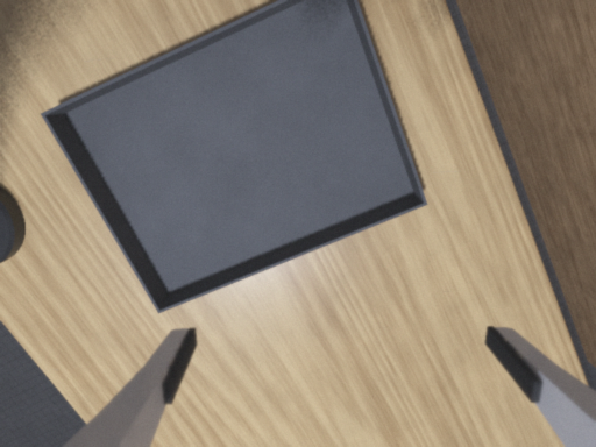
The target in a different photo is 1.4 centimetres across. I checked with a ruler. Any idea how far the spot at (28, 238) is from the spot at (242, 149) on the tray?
Roughly 23.3 centimetres.
